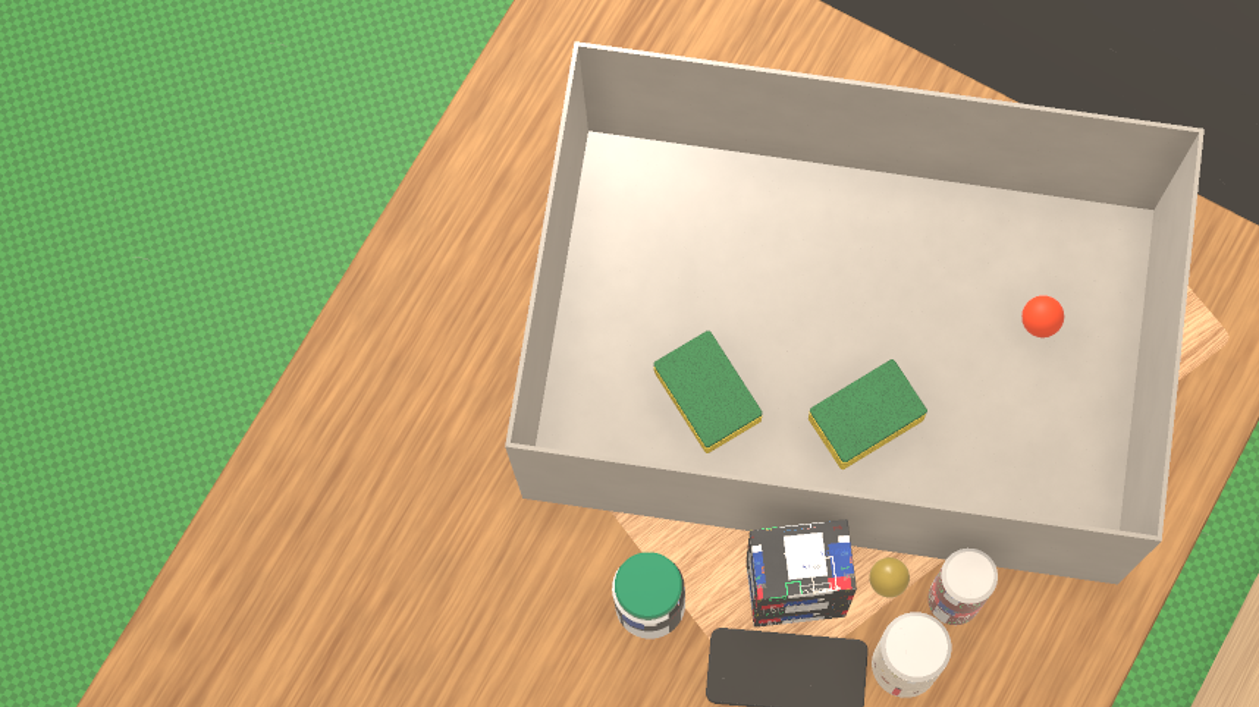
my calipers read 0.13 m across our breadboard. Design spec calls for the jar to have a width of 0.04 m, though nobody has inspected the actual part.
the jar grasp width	0.07 m
